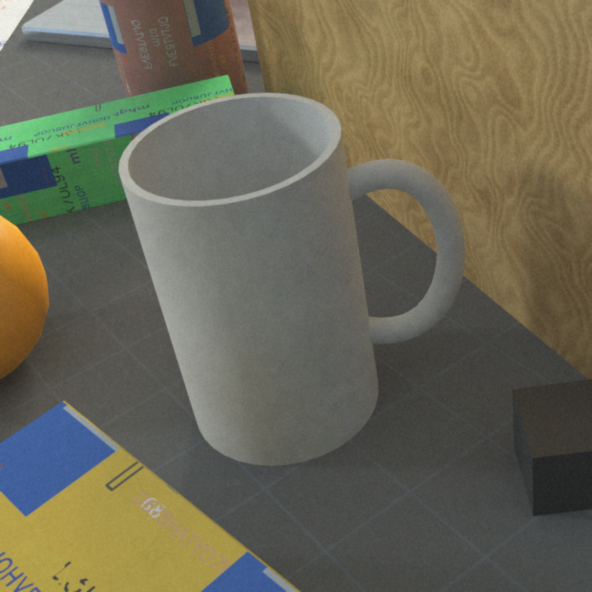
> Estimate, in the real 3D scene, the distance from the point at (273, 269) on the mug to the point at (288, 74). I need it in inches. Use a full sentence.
As the crow flies, the point at (273, 269) on the mug to the point at (288, 74) is 10 inches.
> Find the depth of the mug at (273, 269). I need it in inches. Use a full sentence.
Relative to the camera, the mug at (273, 269) sits at a depth of 11 inches.
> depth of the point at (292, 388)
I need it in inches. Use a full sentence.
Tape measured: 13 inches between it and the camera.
The camera is separated from the point at (292, 388) by 13 inches.
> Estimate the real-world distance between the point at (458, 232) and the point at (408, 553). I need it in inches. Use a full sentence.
Taking depth into account, the point at (458, 232) and the point at (408, 553) are 4 inches apart.
